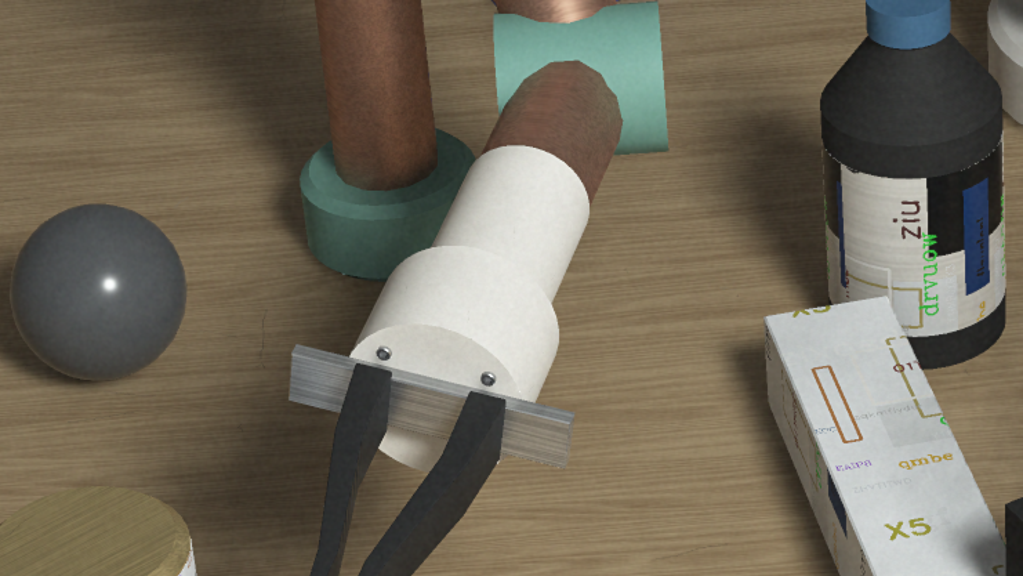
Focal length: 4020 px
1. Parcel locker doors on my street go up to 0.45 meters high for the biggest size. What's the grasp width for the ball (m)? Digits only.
0.07
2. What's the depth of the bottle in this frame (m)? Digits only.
1.44
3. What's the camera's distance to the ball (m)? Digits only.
1.48
